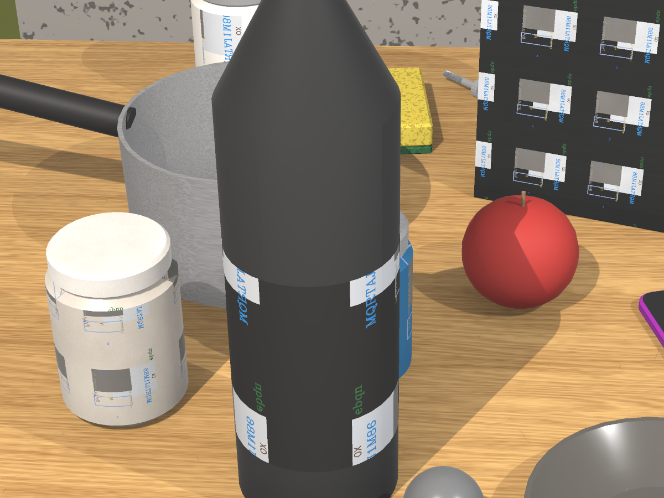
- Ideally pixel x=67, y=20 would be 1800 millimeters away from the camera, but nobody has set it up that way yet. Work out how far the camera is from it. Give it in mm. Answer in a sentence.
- In camera coordinates, pixel x=67, y=20 has a depth of 1496 millimeters.
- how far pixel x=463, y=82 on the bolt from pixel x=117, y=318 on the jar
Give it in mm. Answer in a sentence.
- Measured in 3D, the distance from pixel x=463, y=82 on the bolt to pixel x=117, y=318 on the jar is 479 millimeters.
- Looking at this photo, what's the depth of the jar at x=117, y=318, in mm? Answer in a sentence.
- The jar at x=117, y=318 sits 797 millimeters from the camera.
